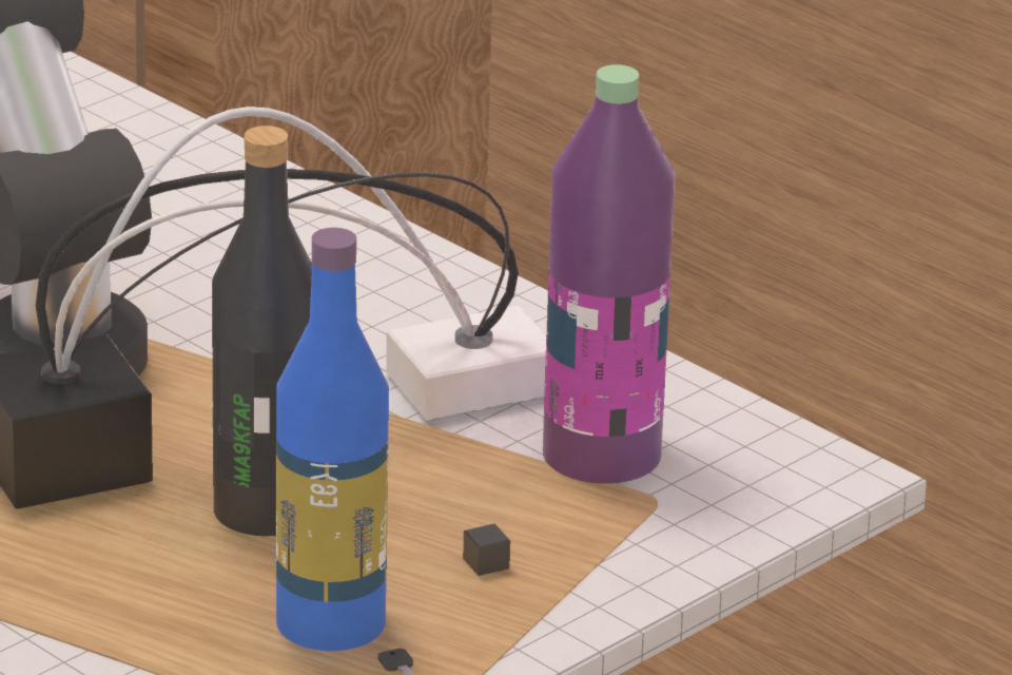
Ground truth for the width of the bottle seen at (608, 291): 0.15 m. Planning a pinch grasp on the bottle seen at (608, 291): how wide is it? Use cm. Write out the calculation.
Real size = 15.0 cm (as stated)
There's nothing to calculate: the width is 15.0 cm.
